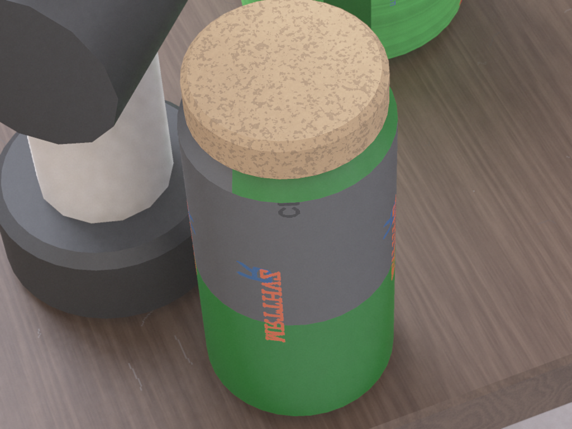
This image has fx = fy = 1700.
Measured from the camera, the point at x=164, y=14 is 49.5 cm away.
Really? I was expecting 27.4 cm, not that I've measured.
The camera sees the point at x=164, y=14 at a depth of 49.5 cm.
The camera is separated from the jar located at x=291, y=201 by 45.2 cm.
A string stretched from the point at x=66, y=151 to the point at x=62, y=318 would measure 7.2 cm.
